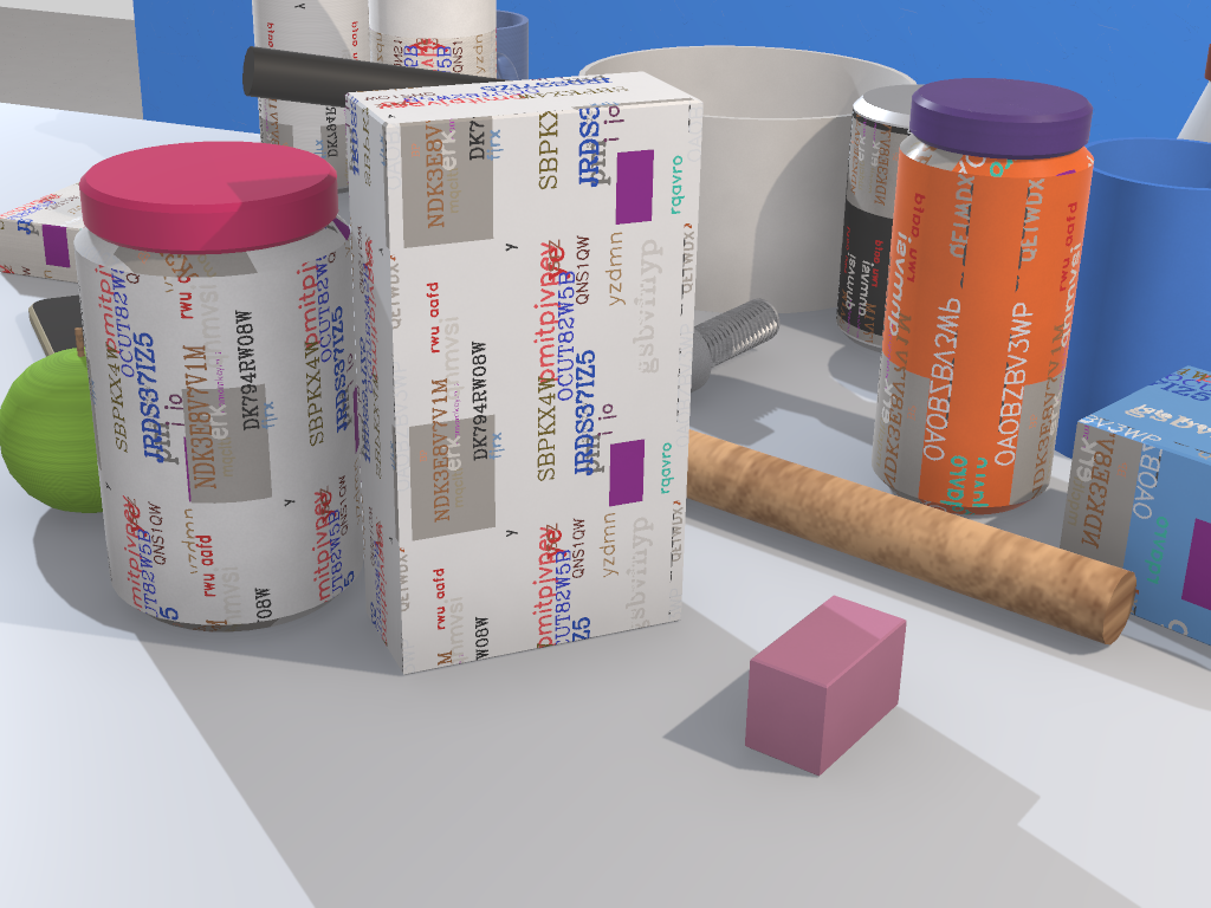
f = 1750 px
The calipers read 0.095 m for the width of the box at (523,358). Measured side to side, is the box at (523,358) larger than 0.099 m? No
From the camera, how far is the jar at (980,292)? 0.573 m
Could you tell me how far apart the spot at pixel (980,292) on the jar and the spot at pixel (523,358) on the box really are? 0.173 m
